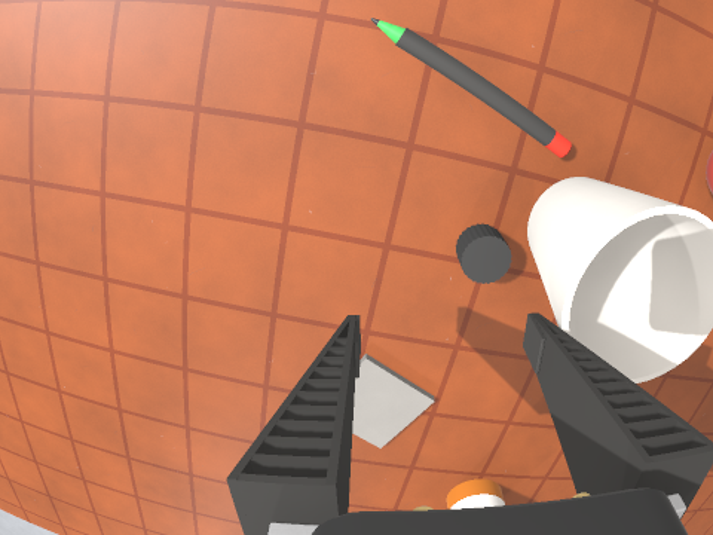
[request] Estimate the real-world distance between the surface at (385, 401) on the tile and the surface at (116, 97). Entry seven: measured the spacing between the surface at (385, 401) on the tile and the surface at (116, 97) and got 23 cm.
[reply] 23 cm.
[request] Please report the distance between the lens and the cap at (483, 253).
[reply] About 23 cm.
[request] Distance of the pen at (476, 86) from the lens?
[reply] About 20 cm.
